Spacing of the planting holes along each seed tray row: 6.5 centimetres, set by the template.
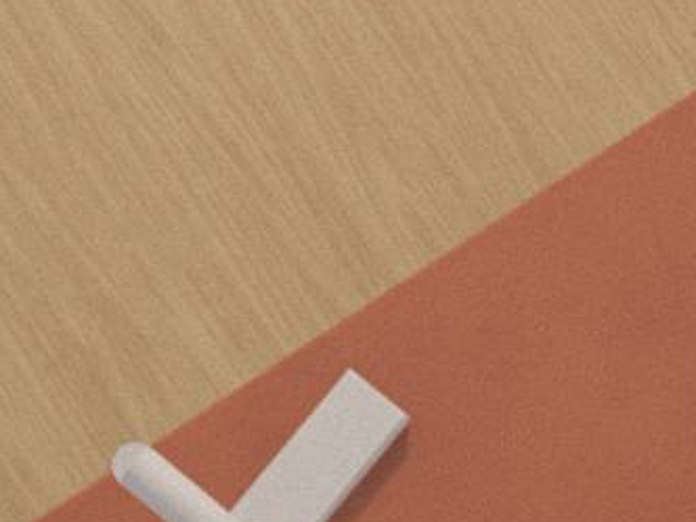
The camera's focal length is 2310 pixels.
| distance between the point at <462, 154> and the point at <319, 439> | 69 centimetres. |
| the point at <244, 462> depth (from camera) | 89 centimetres. |
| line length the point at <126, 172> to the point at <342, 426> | 70 centimetres. |
